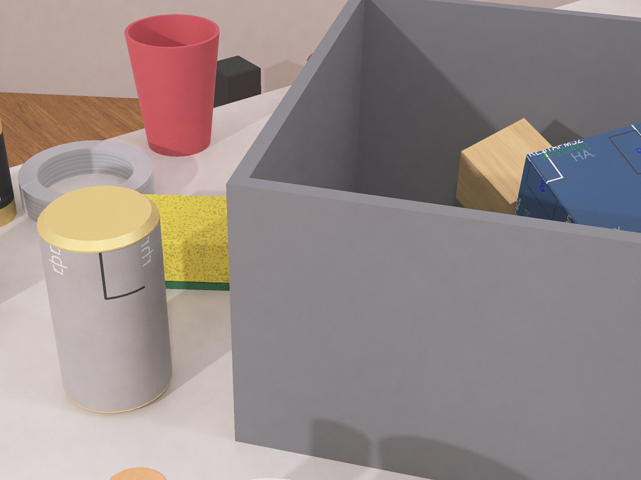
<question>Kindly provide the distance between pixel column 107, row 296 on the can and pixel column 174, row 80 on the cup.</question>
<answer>31.7 cm.</answer>
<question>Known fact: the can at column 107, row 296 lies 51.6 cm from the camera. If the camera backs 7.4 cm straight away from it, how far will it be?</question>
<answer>59 cm.</answer>
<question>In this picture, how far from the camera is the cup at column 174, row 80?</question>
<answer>78.9 cm.</answer>
